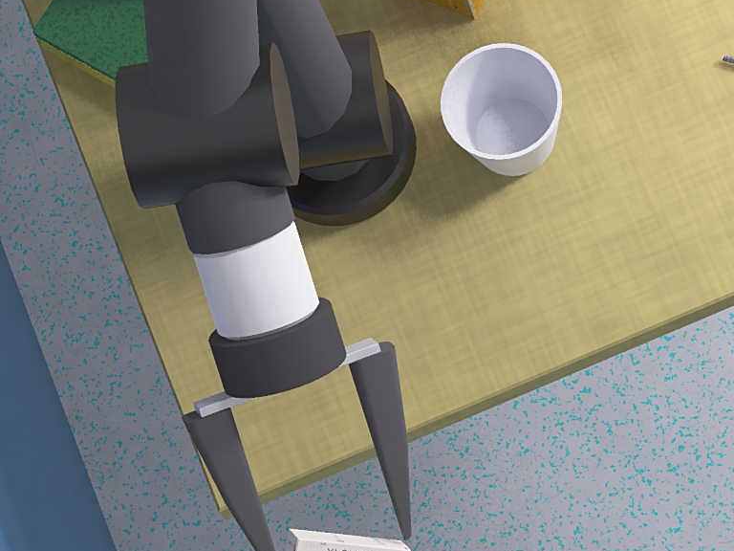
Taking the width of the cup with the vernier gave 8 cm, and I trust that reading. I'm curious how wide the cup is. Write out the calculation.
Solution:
Actual span = 8.0 cm (given)
There's nothing to calculate: the width is 8.0 cm.
